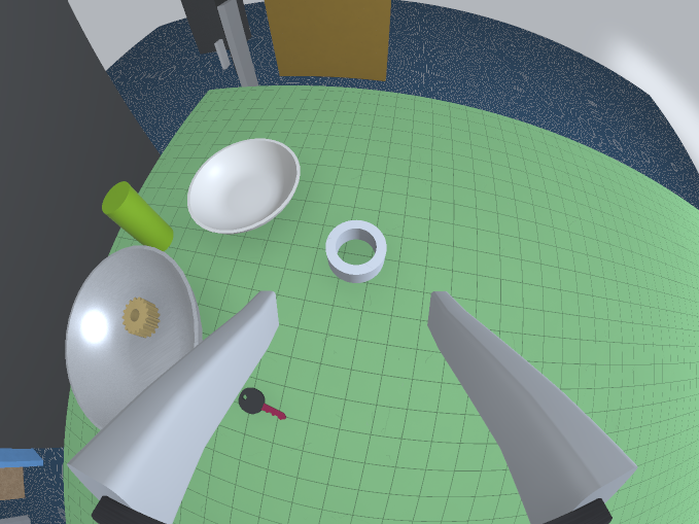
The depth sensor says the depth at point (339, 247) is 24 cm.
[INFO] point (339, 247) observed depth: 24 cm
